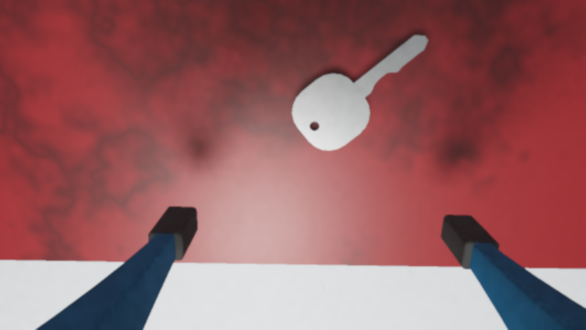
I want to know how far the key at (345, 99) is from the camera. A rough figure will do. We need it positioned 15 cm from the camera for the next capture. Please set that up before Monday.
16 cm
